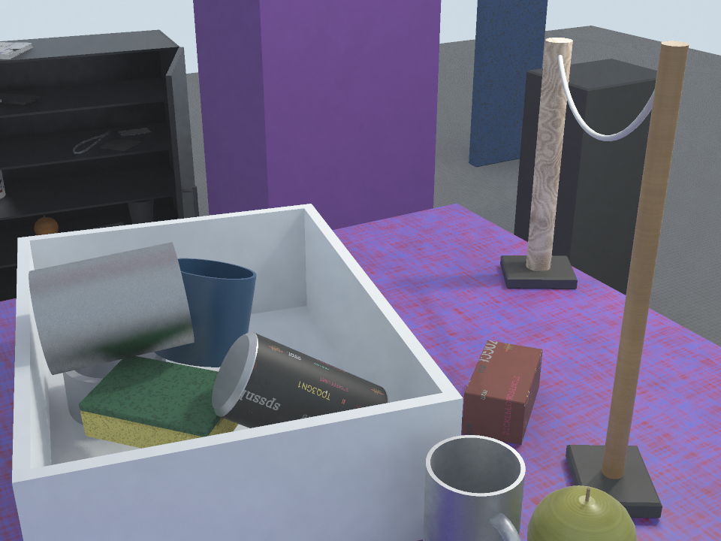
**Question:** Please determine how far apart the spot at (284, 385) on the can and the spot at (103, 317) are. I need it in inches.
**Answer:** About 6in.

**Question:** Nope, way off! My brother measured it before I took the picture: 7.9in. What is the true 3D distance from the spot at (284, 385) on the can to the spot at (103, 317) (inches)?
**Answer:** 7.9in.

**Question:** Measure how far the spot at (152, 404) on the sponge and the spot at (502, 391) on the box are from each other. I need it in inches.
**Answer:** About 15.4in.

